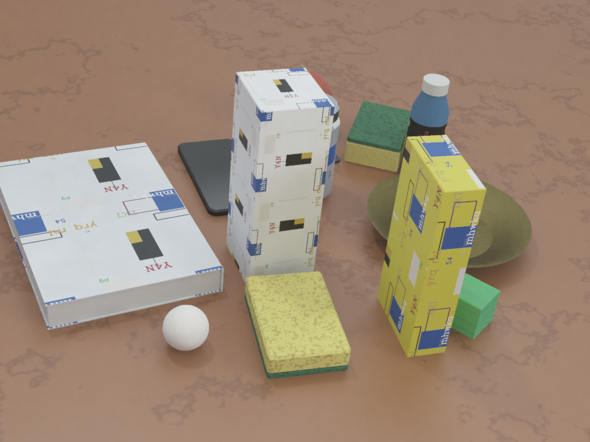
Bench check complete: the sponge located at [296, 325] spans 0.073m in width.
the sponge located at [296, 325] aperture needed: 0.073m.
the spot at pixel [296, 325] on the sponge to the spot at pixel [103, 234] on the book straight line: 0.204m.
